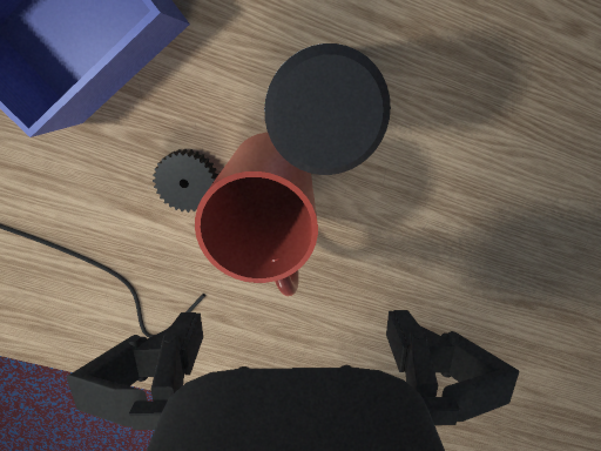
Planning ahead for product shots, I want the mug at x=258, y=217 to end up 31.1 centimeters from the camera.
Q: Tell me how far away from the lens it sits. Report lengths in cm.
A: 27.9 centimeters
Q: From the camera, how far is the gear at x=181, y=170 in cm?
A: 27.6 centimeters
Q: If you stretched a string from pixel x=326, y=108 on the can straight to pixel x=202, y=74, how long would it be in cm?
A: 15.7 centimeters
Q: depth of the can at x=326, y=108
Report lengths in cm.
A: 14.5 centimeters
